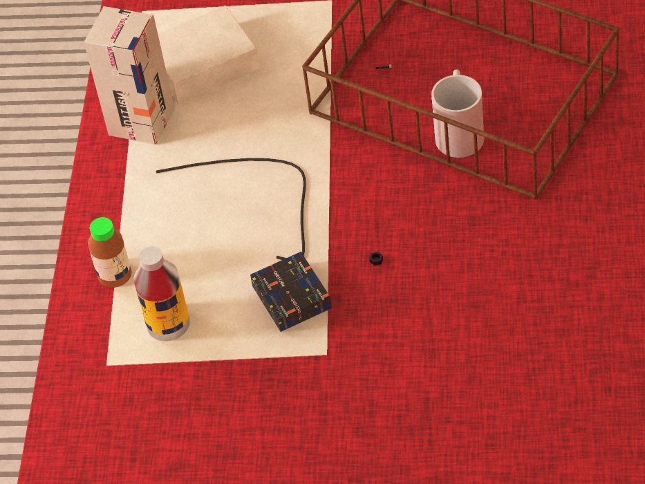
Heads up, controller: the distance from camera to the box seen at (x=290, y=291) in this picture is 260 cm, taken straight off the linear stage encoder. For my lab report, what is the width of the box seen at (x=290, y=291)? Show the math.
Distance ≈ 260.0 cm (as stated)
Opposite edges: (263, 304), (318, 278)
Apparent span = √((318 - 263)² + (304 - 278)²) = 61 px
Focal length ≈ 2020 px
Physical span = distance · apparent span / focal length = 260.0 · 61 / 2020 = 7.9 cm
